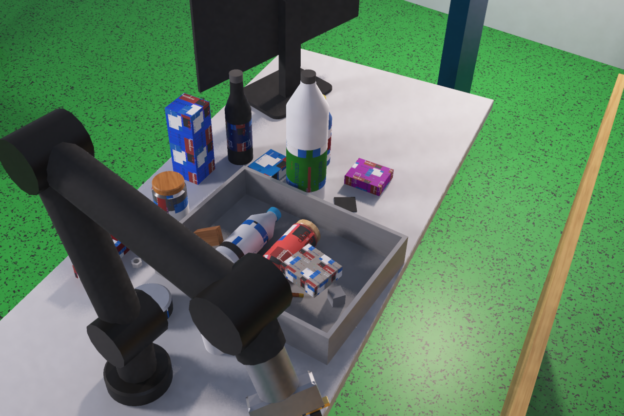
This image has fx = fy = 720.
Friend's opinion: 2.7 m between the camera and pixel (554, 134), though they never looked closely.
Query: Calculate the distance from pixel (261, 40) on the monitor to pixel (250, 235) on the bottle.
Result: Roughly 0.6 m in a straight line.
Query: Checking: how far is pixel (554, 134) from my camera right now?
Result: Maybe 3.1 m.
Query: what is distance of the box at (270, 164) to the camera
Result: 1.6 m from the camera.
